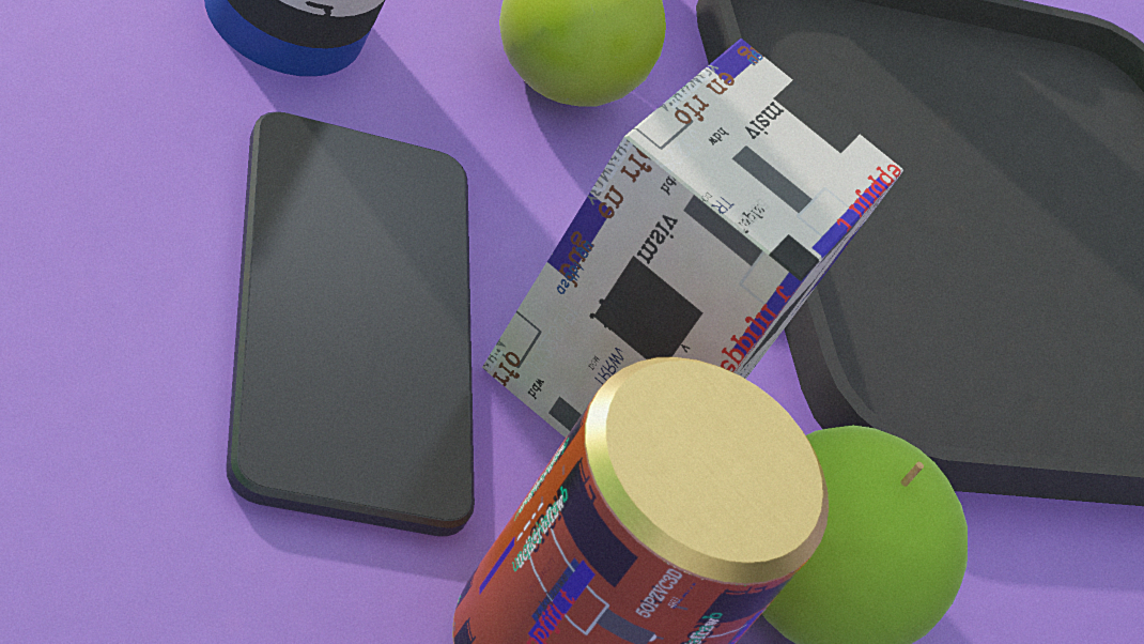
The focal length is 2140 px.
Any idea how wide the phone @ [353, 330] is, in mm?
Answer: 78 millimetres wide.
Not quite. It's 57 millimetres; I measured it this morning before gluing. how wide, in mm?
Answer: 57 millimetres
